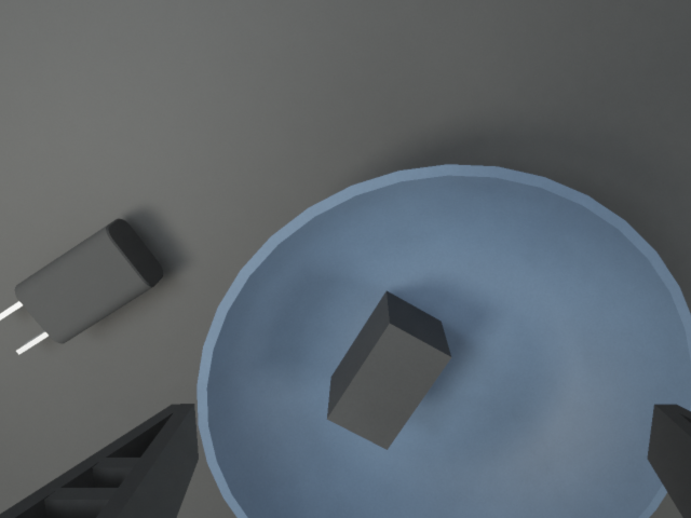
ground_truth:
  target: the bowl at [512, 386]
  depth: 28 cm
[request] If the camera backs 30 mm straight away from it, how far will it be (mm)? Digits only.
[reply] 310
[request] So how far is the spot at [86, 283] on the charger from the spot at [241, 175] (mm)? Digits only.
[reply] 71
